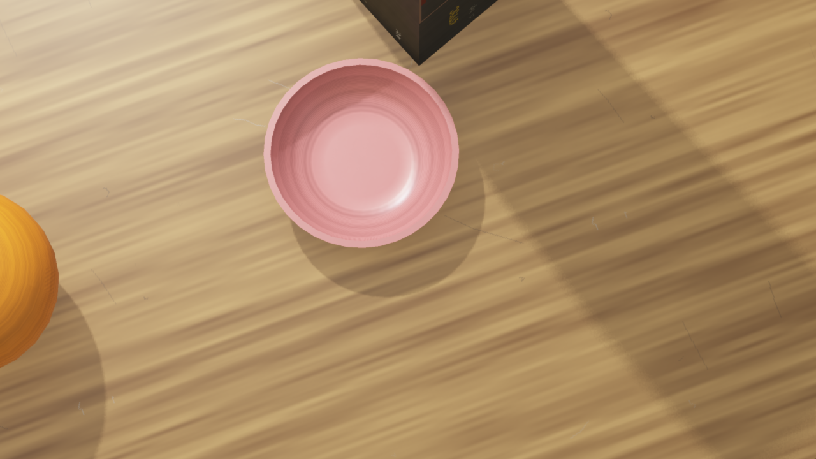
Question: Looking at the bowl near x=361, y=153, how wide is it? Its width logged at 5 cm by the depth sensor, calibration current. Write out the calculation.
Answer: Actual span = 5.0 cm (as stated)
No estimate is needed, so the answer is 5.0 cm.
